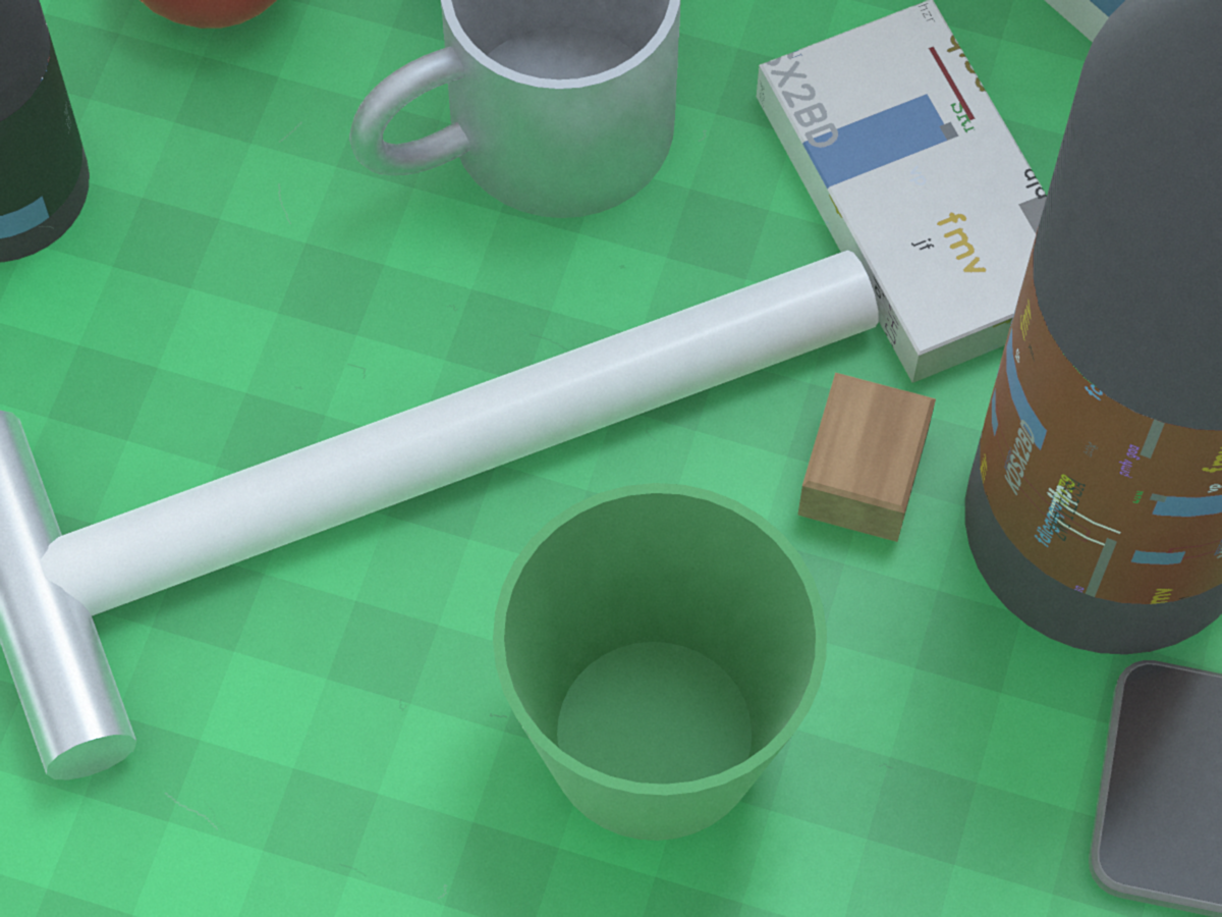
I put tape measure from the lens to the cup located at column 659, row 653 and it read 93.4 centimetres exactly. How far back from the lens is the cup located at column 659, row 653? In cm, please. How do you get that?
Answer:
Depth = 93.4 cm (your figure)
No estimate is needed, so the answer is 93.4 cm.
